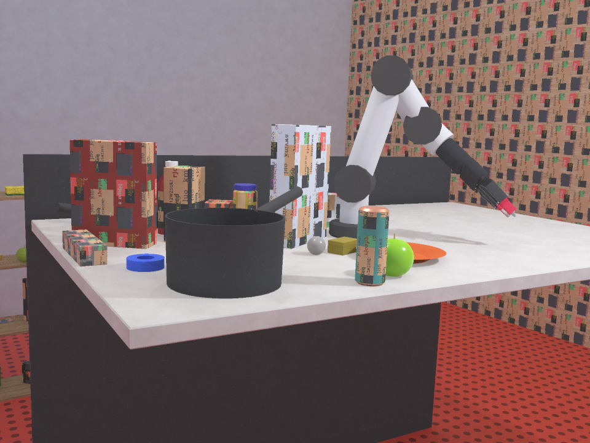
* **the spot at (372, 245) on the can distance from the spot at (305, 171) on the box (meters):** 0.38
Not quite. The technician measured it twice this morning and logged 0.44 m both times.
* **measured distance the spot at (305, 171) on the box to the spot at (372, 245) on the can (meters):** 0.44
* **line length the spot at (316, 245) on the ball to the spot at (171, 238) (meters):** 0.45
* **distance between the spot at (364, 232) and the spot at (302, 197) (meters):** 0.4
